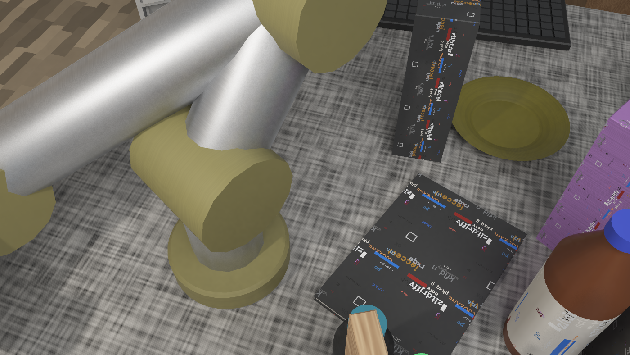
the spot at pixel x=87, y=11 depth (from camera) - 2.323 meters.
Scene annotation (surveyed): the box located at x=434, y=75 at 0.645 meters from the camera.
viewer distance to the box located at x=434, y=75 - 0.645 meters.
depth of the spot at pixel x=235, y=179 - 0.467 meters.
